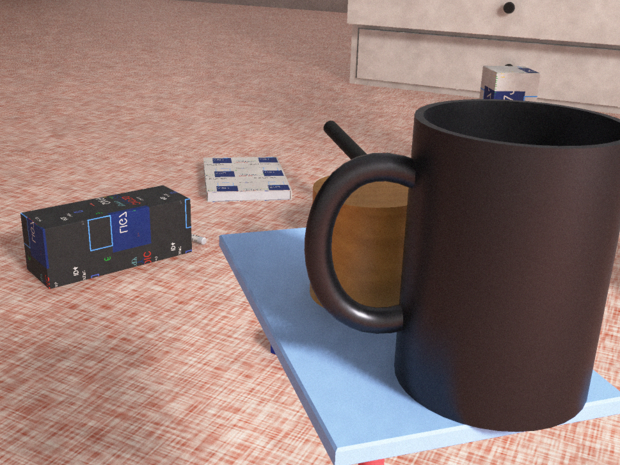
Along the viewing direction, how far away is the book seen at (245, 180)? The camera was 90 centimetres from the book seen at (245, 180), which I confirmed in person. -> 90 centimetres
